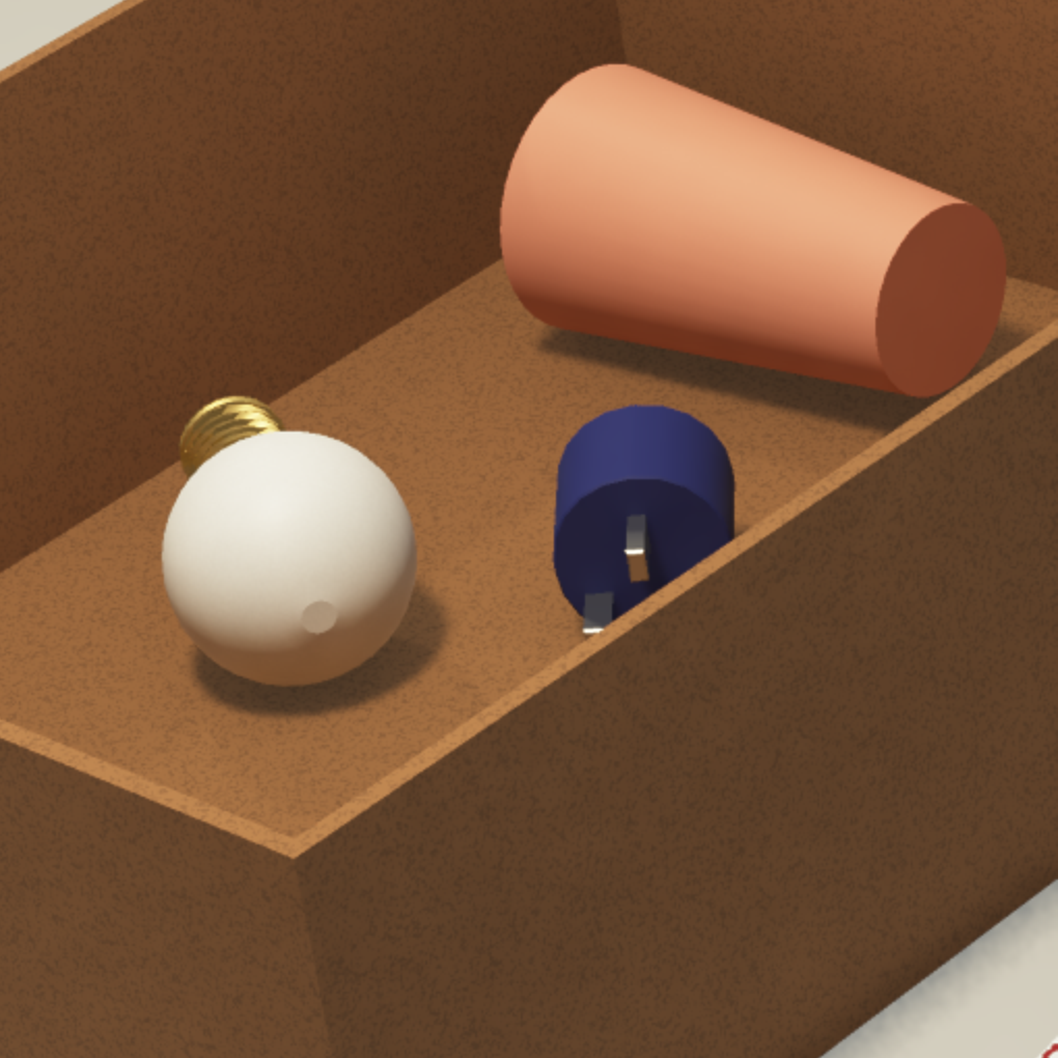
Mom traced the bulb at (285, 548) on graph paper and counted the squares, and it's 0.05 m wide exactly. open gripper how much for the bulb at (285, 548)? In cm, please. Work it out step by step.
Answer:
Physical size = 5.0 cm (as stated)
So the width is 5.0 cm.
